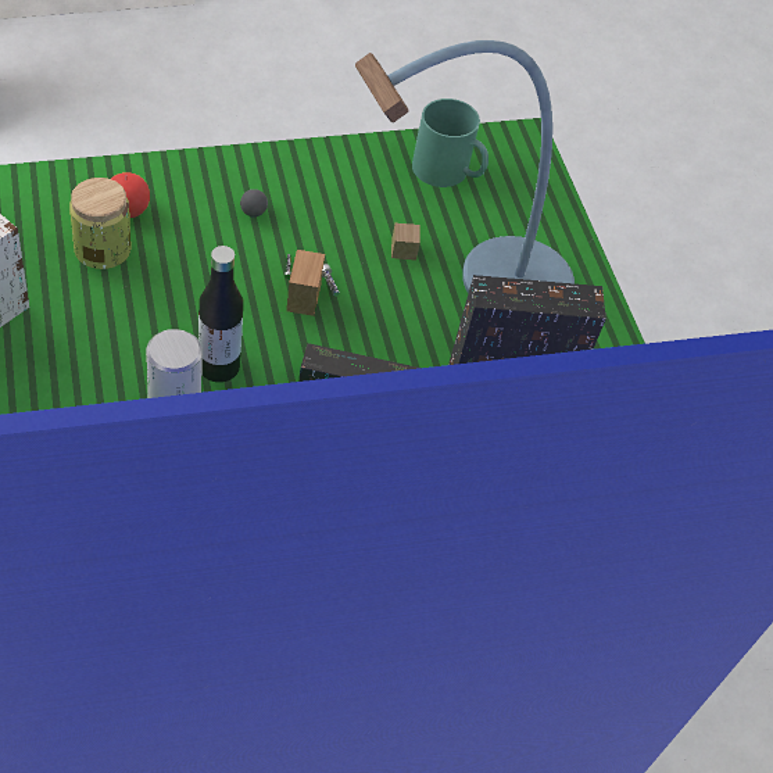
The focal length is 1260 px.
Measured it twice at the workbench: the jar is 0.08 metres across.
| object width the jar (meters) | 0.08 |
